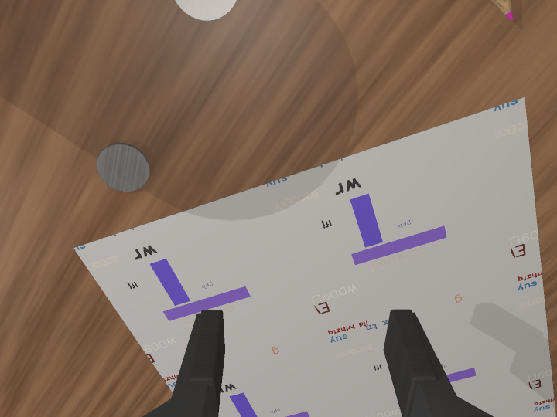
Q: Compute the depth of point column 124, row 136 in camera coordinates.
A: about 19.4cm
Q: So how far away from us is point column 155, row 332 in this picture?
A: about 24.5cm
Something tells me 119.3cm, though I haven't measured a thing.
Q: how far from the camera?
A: about 24.5cm
